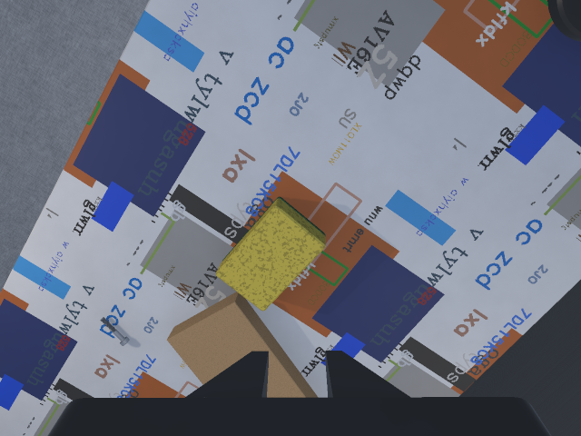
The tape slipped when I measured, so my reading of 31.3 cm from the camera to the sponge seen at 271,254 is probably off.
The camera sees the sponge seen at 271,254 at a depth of 47.6 cm.
